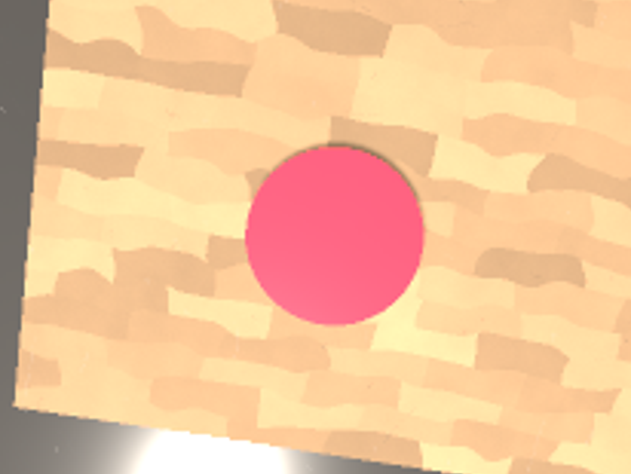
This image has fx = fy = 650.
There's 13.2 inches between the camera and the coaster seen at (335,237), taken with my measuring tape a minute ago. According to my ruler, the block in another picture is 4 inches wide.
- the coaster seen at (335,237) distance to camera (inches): 13.2
